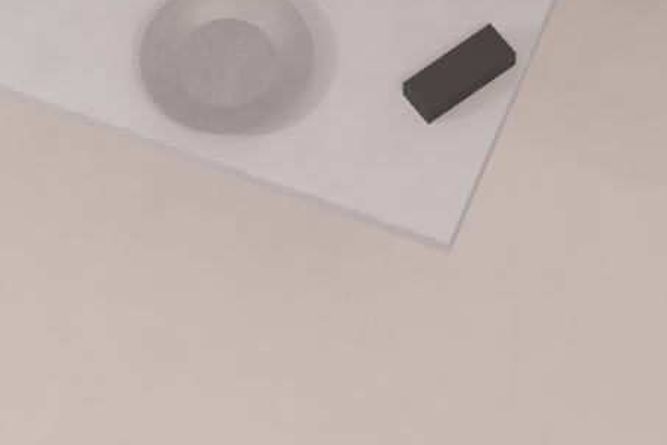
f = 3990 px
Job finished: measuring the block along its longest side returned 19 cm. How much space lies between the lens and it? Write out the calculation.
Real size ≈ 19.0 cm (from the question)
Edges: (413, 105), (506, 41)
Size in the image = √((506 − 413)² + (105 − 41)²) = 113 px
Distance = focal length × real size ÷ size in the image = 3990 × 19.0 ÷ 113 = 670.9 cm
